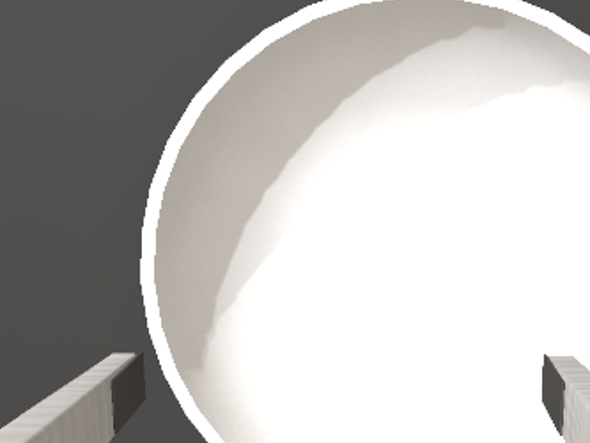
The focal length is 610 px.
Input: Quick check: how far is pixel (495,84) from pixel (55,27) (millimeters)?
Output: 123 mm
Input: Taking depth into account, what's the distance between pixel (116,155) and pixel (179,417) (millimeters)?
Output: 78 mm
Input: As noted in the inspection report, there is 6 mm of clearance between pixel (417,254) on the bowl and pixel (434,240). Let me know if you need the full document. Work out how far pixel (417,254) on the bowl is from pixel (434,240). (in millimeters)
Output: 6 mm
